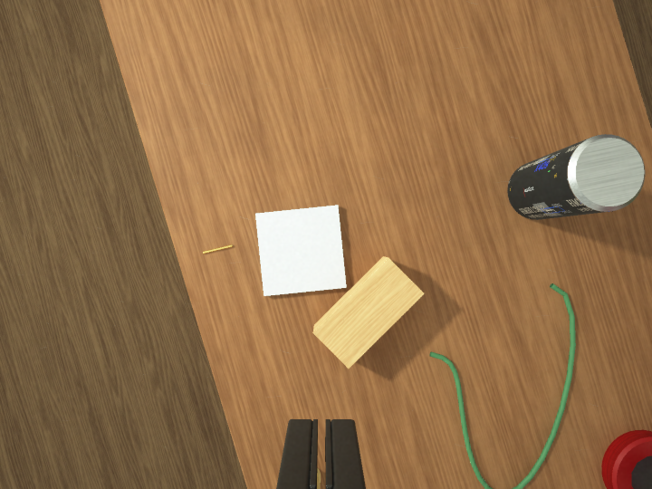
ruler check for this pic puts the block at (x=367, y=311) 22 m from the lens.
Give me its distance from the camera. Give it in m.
Roughly 0.417 m. The 22 m figure must have the wrong number or unit.
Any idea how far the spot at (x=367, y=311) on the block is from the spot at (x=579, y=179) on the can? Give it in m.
approximately 0.225 m
